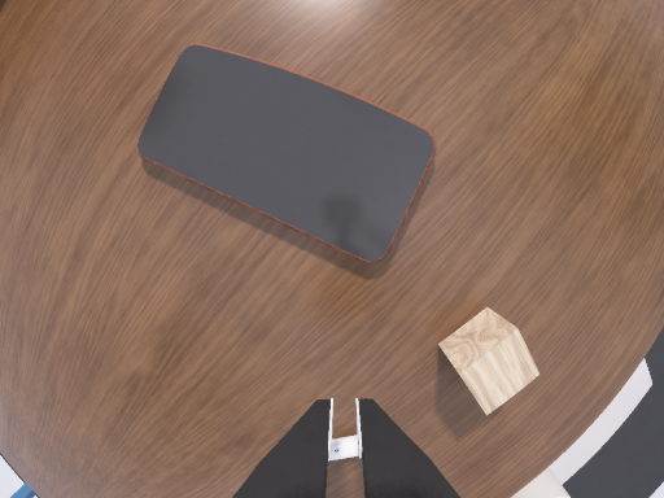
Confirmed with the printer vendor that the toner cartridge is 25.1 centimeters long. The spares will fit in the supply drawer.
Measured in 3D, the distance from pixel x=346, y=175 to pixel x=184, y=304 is 11.8 centimeters.
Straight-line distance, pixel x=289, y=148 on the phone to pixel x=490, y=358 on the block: 14.2 centimeters.
